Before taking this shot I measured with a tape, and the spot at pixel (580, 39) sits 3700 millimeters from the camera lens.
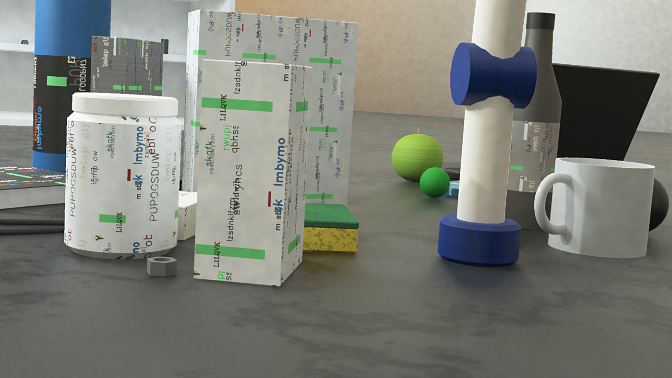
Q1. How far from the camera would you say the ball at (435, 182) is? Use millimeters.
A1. around 1041 millimeters

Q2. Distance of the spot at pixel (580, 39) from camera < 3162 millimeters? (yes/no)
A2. no

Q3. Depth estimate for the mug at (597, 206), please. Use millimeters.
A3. around 732 millimeters

